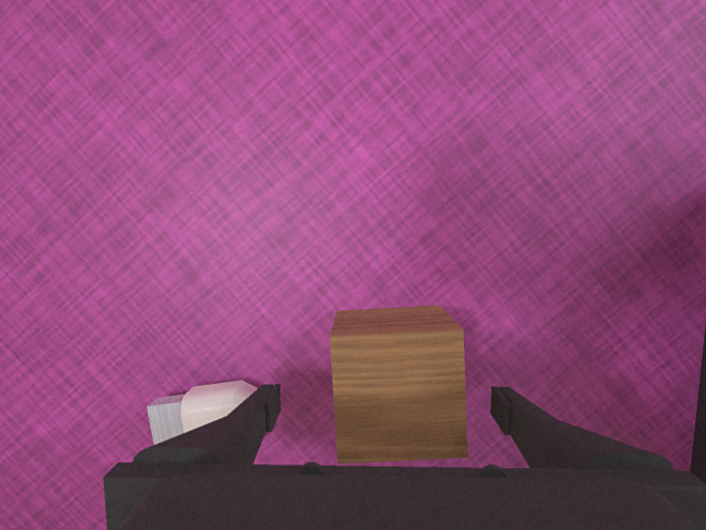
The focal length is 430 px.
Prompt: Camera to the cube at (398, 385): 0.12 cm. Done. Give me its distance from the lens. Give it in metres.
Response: I think there's been a mix-up: it looks like 0.12 m, not 0.12 cm.

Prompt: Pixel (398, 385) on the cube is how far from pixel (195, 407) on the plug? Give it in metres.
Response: 0.071 m.

